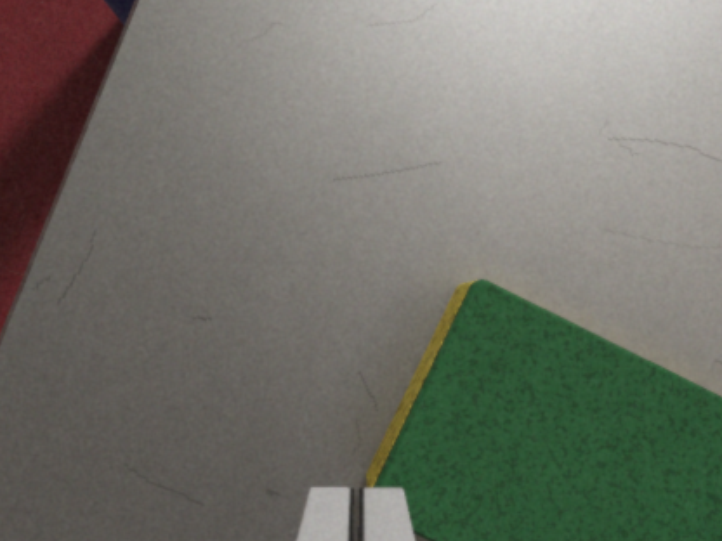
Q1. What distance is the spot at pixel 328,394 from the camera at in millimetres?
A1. 259 mm

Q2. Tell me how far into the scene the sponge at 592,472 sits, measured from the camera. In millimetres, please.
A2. 221 mm

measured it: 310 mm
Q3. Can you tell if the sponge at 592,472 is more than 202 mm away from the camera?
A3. yes

